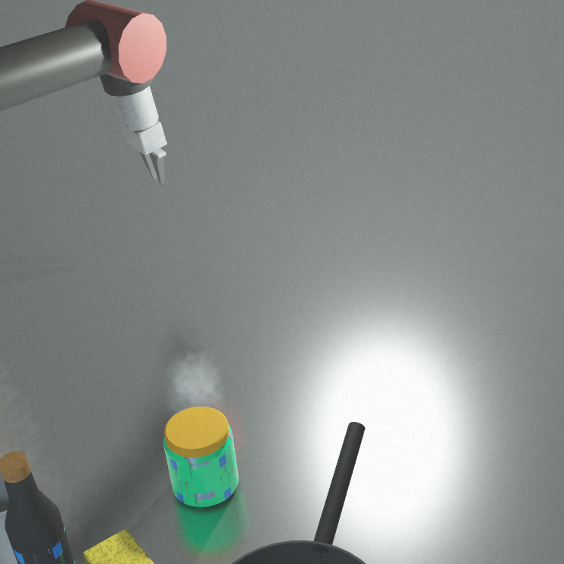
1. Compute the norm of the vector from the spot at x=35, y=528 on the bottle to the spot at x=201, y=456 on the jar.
Estimated: 22.8 centimeters.
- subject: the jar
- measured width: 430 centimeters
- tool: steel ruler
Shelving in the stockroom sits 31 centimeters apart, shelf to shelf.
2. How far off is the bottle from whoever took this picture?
109.4 centimeters or so.
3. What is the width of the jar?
That 430 centimeters doesn't fit this picture. I'd estimate 8.5 centimeters.
